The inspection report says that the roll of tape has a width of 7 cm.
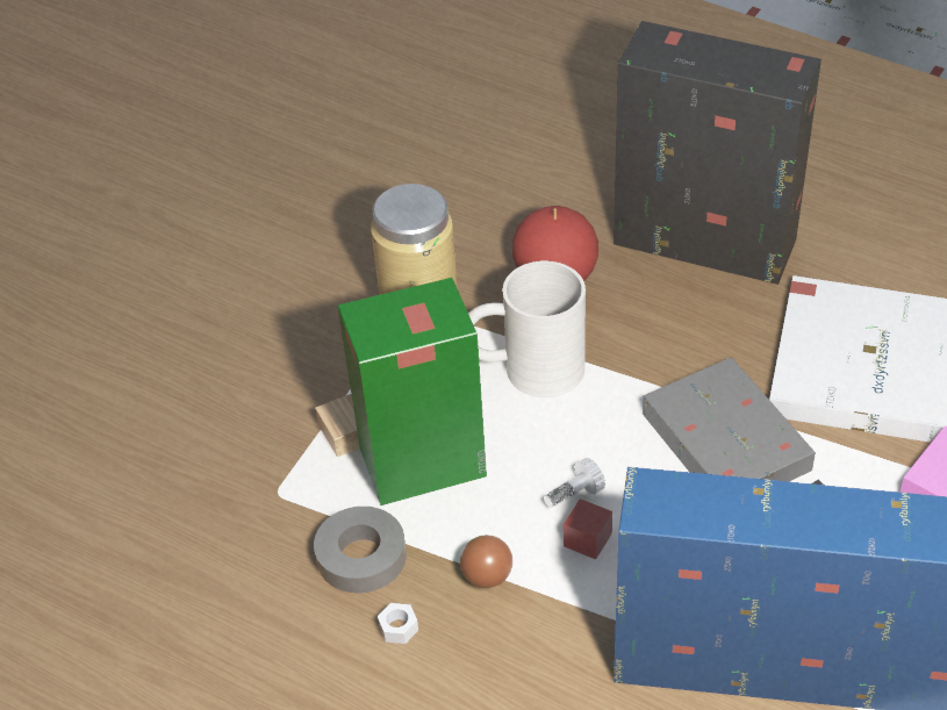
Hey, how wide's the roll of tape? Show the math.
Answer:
Physical size ≈ 7.0 cm (your figure)
There's nothing to calculate: the width is 7.0 cm.
